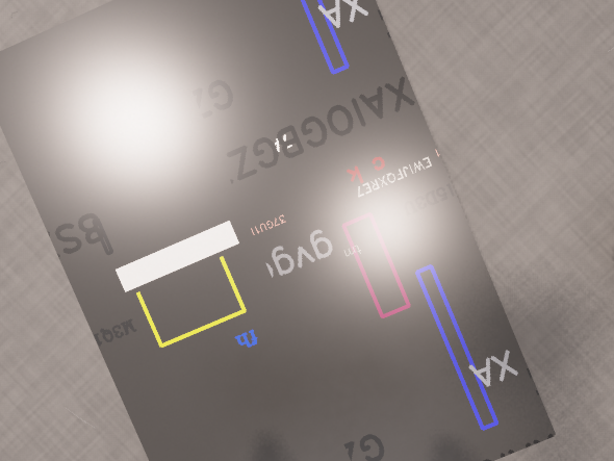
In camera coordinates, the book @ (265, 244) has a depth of 0.214 meters.
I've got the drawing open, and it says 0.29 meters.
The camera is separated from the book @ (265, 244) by 0.29 meters.
